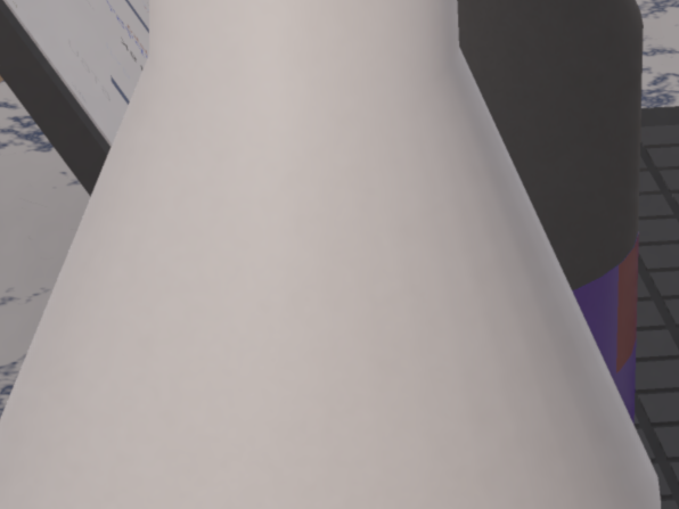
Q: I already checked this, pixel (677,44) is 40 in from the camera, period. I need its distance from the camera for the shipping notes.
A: 40 in.
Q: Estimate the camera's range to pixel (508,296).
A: 11.4 in.
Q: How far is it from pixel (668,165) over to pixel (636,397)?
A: 6.3 in.
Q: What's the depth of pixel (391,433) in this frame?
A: 11.1 in.
